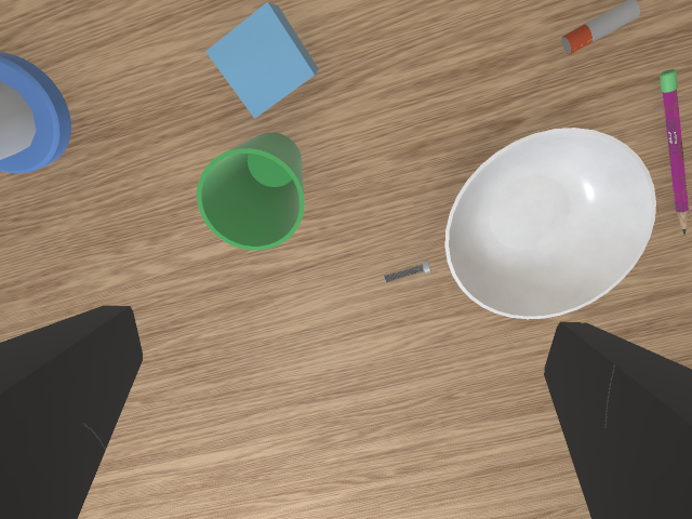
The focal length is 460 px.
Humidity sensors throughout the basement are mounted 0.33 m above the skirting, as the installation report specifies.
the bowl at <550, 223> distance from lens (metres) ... 0.41
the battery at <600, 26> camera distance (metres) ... 0.33
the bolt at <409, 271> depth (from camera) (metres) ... 0.42
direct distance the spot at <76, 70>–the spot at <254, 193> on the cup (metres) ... 0.16
